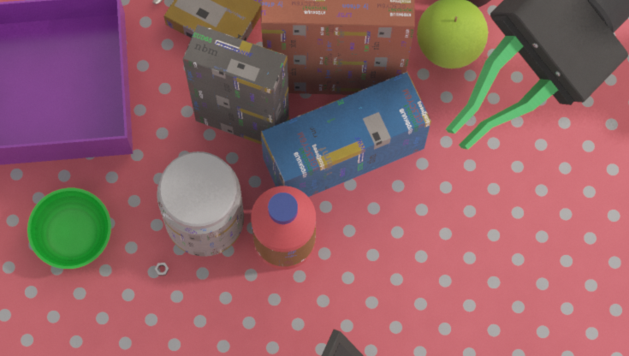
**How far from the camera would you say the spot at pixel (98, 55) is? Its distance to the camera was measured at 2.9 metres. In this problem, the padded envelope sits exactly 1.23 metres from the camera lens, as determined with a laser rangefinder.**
2.9 metres

